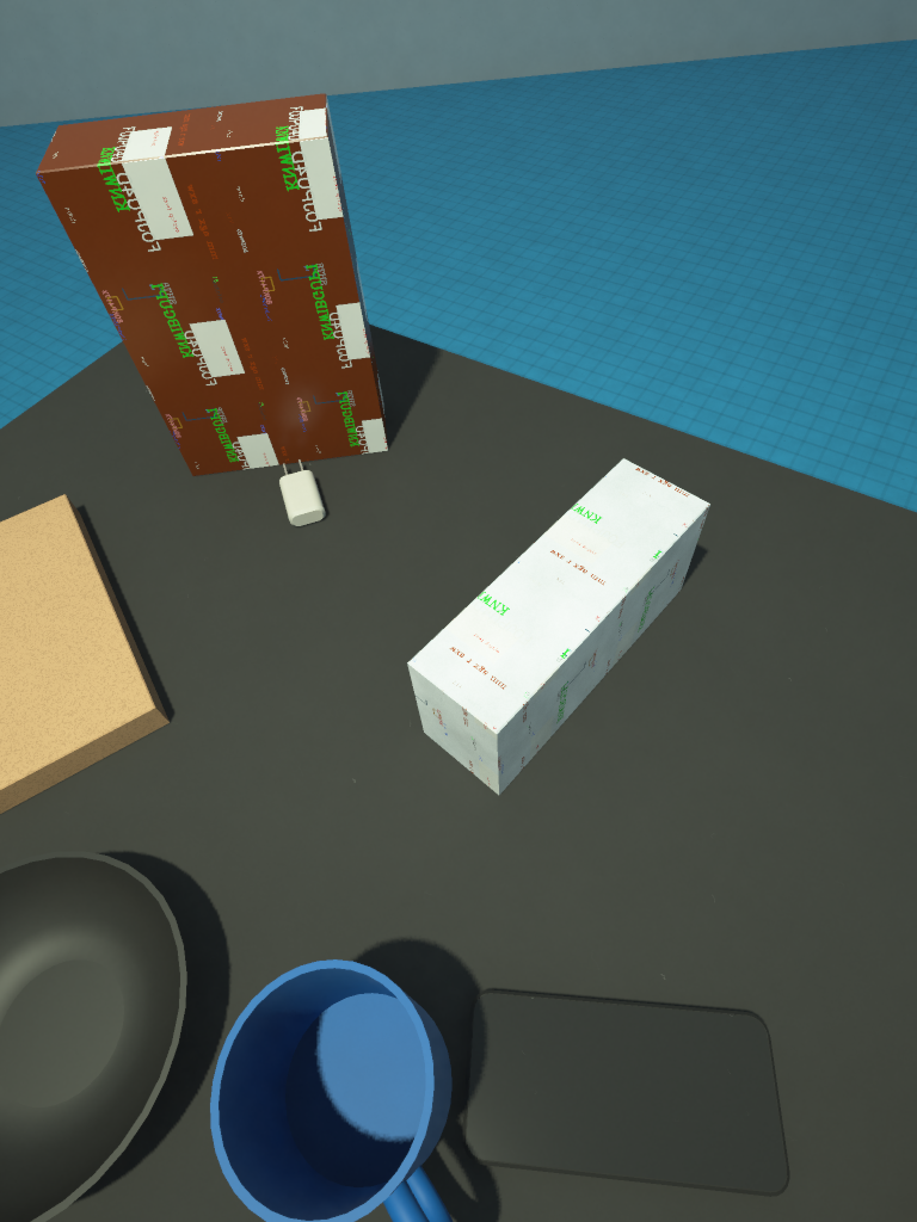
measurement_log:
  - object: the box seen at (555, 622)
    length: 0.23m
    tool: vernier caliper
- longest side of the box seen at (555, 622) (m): 0.23
